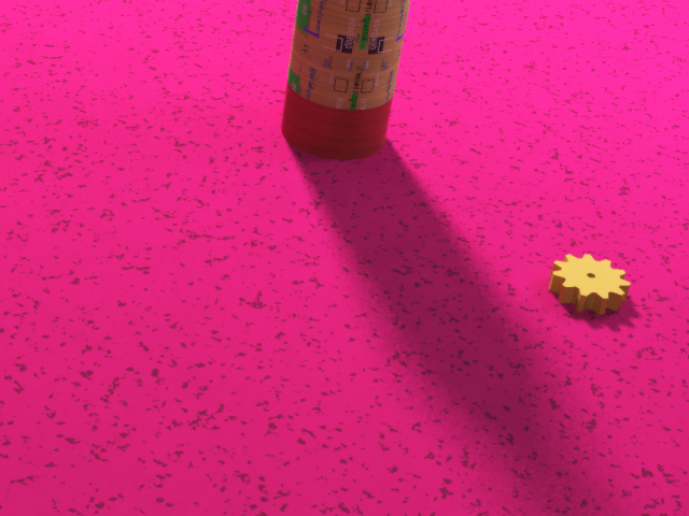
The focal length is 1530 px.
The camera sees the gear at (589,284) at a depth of 0.959 m.
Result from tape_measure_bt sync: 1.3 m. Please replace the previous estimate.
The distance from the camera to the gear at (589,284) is 1.3 m.
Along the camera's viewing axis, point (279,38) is 1.658 m out.
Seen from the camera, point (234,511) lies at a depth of 1.033 m.
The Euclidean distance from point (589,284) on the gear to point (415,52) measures 0.47 m.
